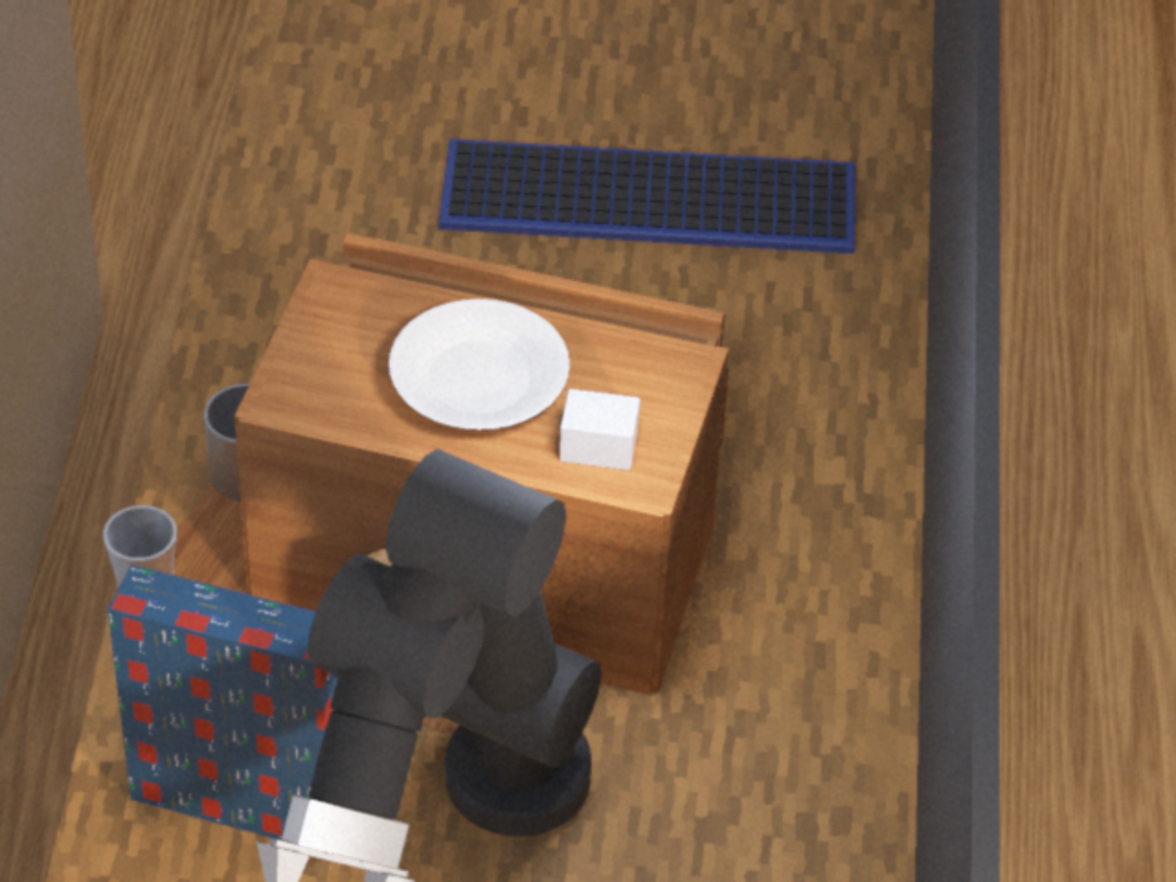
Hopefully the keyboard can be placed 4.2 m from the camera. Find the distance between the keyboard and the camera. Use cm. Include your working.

True size ≈ 43.1 cm
Endpoints: (443, 184), (852, 208)
Size in pixels = sqrt((852 - 443)^2 + (208 - 184)^2) = 410 px
Focal length ≈ 3300 px
Depth = focal length * true size / size in pixels = 3300 * 43.1 / 410 = 346.9 cm
